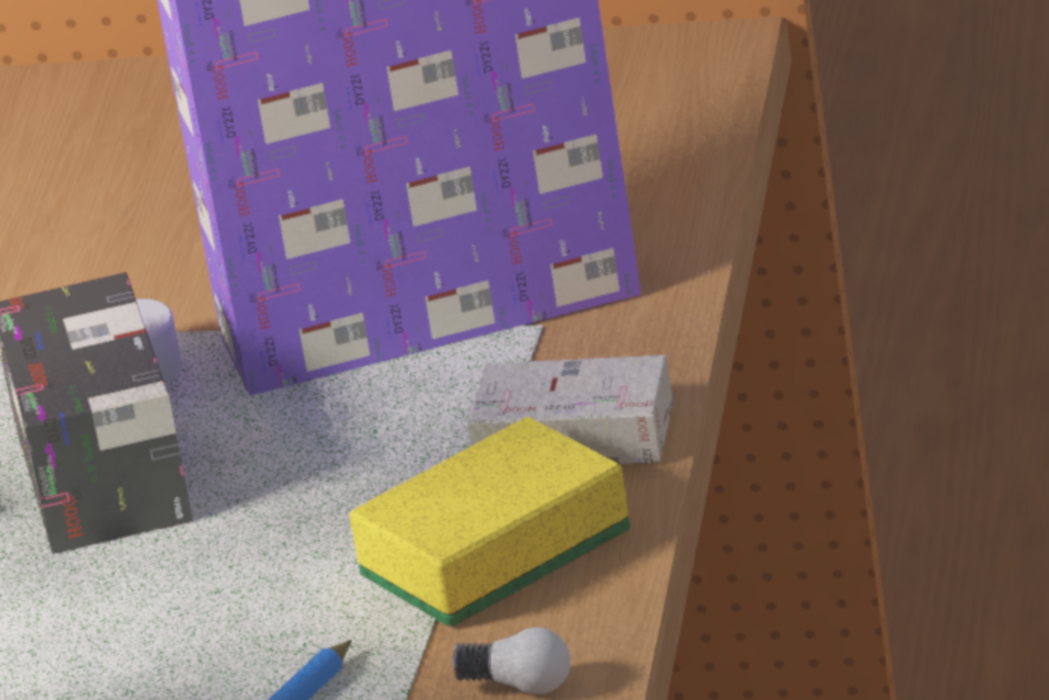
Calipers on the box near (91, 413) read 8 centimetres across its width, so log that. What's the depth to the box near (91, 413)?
295 centimetres
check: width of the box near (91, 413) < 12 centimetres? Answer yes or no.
yes
